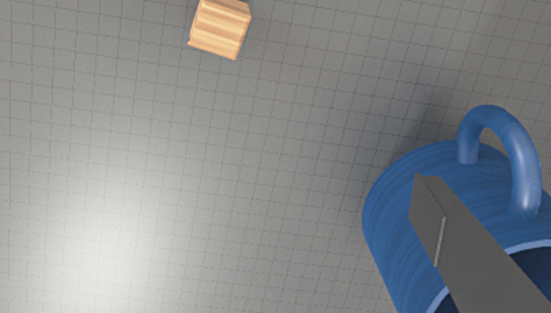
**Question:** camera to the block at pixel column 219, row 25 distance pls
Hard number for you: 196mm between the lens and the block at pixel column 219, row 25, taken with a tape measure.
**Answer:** 196mm

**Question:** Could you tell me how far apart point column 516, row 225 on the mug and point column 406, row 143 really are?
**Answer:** 73mm

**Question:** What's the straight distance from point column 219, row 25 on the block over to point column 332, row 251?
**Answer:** 156mm

